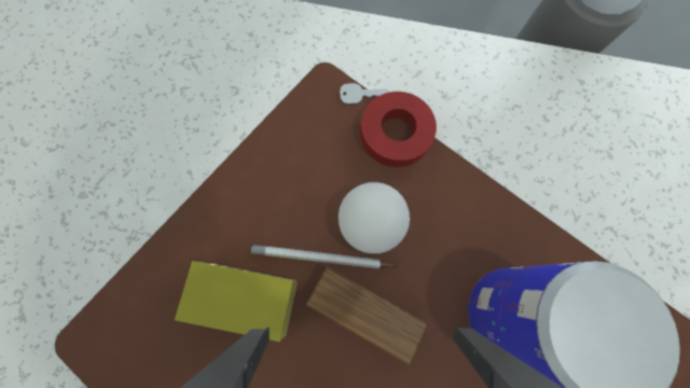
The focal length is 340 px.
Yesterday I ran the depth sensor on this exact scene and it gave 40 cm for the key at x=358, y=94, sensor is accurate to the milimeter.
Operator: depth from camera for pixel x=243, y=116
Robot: About 39.7 cm.
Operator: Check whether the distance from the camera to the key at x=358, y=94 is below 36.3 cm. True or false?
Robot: False.
